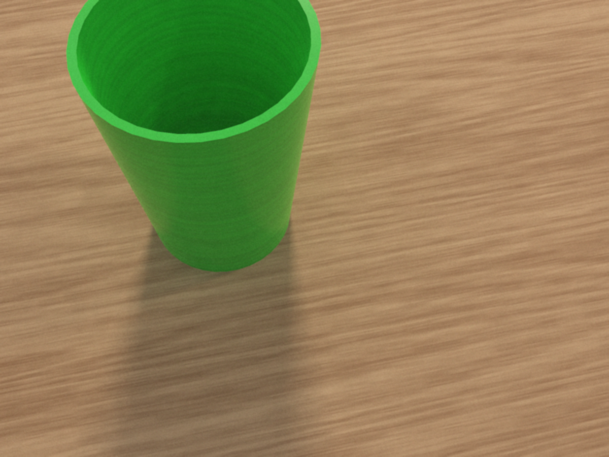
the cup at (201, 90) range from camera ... 32.3 cm
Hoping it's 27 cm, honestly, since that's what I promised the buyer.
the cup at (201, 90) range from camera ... 32.3 cm
